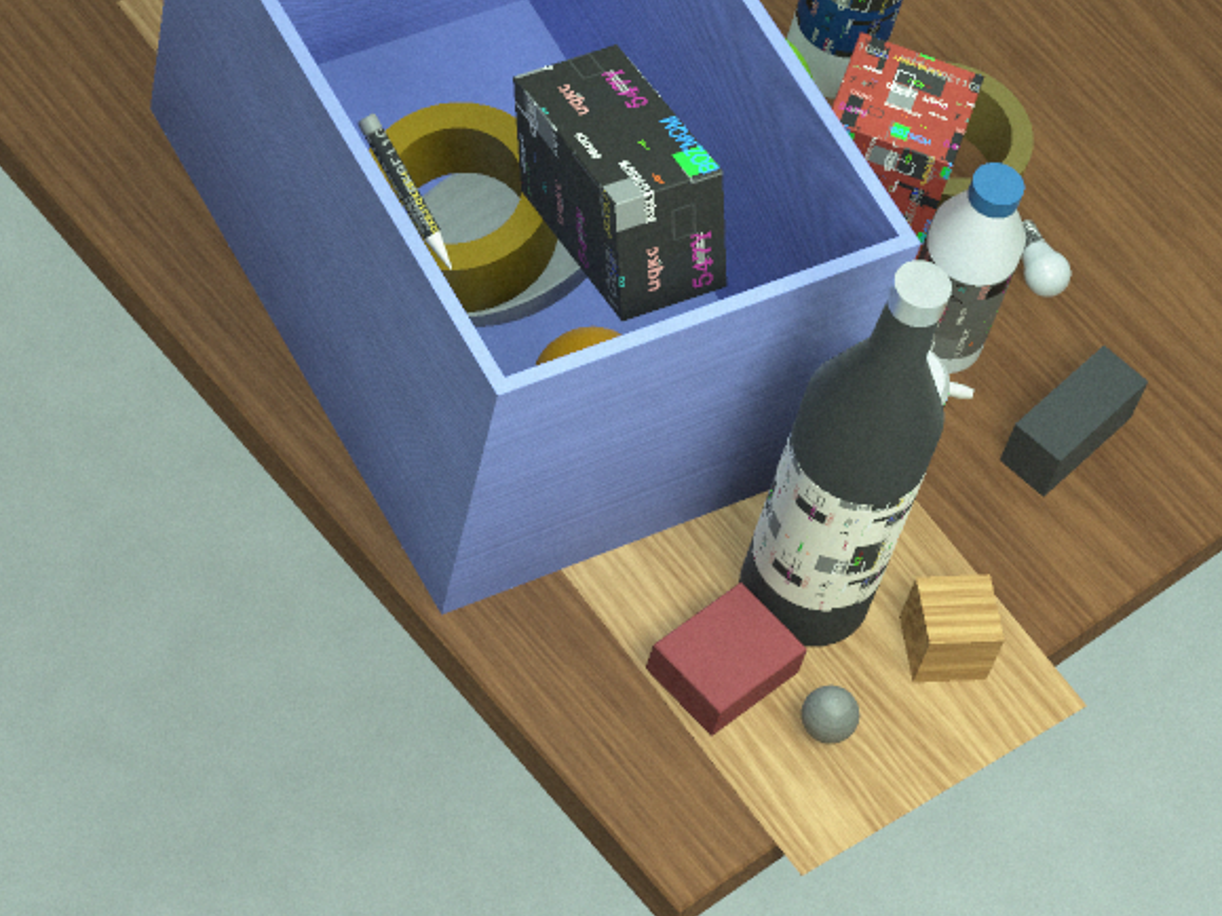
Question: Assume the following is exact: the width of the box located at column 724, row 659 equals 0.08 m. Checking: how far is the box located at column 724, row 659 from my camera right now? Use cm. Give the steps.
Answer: True size ~ 8.0 cm (from the question)
Opposite edges: (673, 697), (778, 619)
Size in pixels = sqrt((778 - 673)**2 + (697 - 619)**2) = 131 px
Focal length ~ 4300 px
Distance = focal length * true size / size in pixels = 4300 * 8.0 / 131 = 262.6 cm
